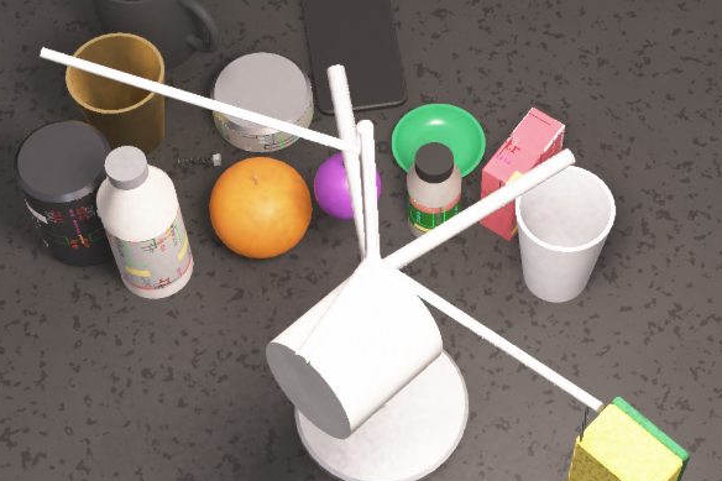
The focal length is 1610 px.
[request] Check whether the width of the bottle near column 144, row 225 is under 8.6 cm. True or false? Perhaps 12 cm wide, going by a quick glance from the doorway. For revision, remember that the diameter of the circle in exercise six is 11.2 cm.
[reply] True
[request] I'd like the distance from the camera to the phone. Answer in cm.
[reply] 141.3
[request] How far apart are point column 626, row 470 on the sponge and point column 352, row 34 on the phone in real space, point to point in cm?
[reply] 57
